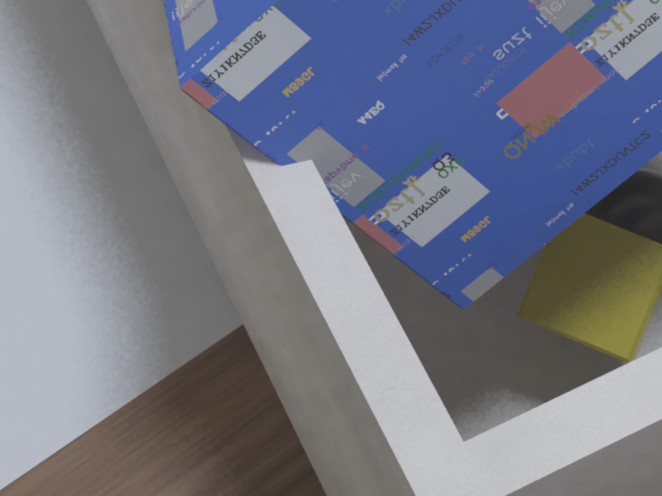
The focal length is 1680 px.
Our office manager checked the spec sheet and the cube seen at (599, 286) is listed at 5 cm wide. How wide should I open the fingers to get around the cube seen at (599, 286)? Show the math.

Real span = 5.0 cm (your figure)
So the width is 5.0 cm.
